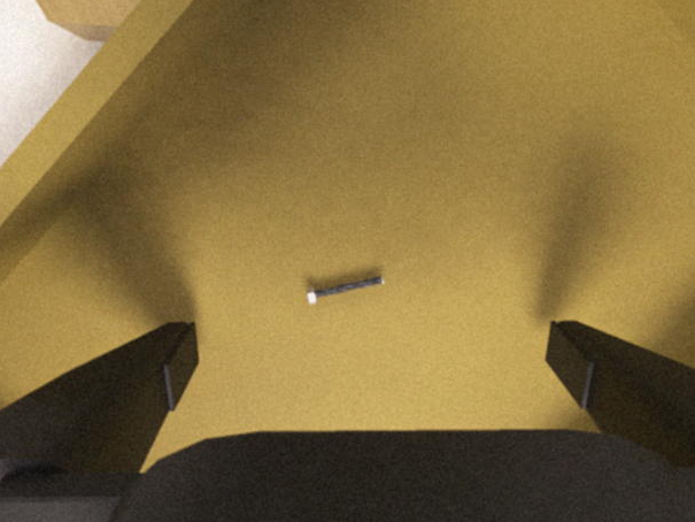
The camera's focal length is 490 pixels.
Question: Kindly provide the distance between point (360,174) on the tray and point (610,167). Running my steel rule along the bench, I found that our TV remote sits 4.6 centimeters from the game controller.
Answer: 7.5 centimeters

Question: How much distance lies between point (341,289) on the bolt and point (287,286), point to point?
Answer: 1.6 centimeters

